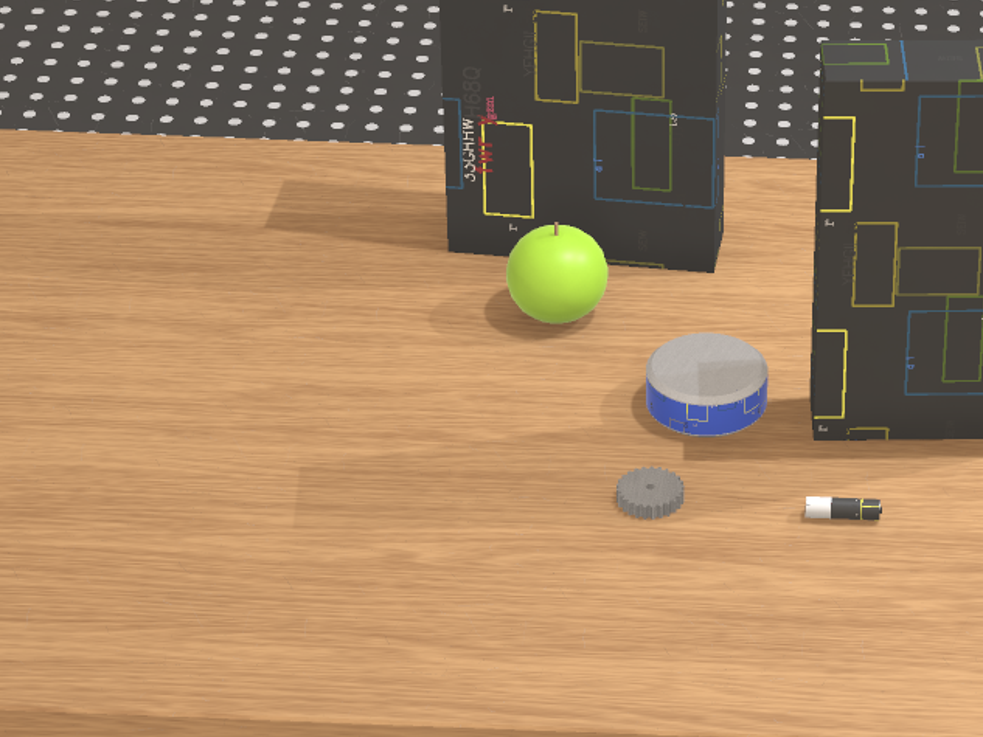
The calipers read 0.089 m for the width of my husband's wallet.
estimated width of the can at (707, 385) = 0.08 m
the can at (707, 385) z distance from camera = 2.52 m
